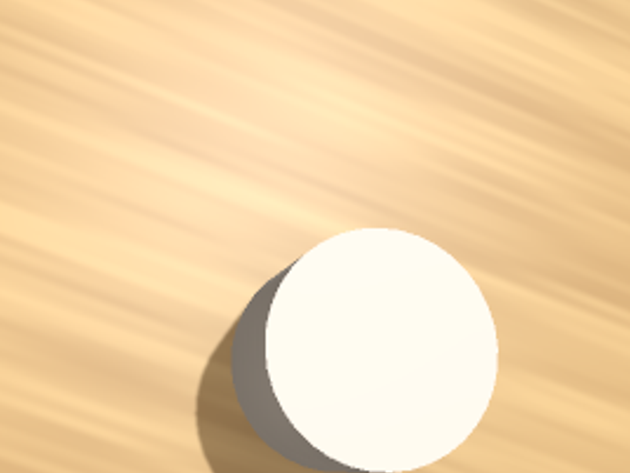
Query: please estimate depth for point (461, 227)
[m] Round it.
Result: 0.19 m.
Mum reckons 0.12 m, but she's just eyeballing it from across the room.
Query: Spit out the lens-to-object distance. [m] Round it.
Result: 0.19 m.
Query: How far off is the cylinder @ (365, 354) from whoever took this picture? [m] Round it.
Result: 0.15 m.
